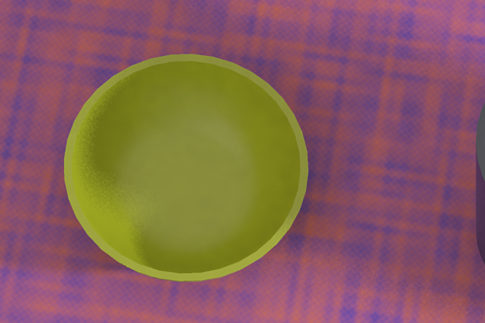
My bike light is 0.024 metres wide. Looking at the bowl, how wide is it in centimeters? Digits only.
9.2
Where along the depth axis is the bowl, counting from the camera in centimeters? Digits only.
92.6
